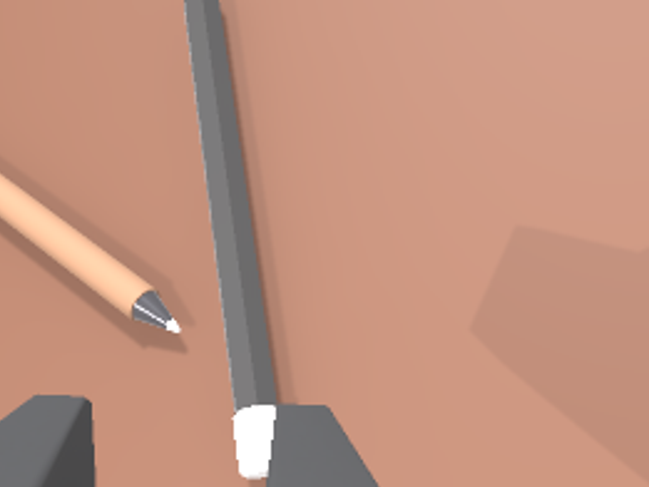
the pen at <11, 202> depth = 8.6 inches
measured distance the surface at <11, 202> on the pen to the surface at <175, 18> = 2.2 inches
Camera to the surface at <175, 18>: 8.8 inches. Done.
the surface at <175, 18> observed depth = 8.8 inches
